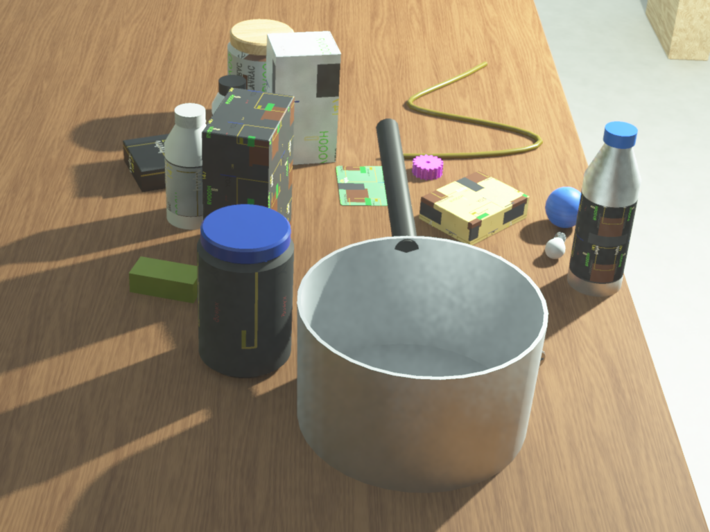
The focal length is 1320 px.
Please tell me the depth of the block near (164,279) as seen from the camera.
1225 millimetres.
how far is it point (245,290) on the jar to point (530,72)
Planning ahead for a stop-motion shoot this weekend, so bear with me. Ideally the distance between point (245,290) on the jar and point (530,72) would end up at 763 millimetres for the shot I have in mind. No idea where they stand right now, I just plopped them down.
752 millimetres.
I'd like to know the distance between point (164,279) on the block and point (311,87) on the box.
311 millimetres.
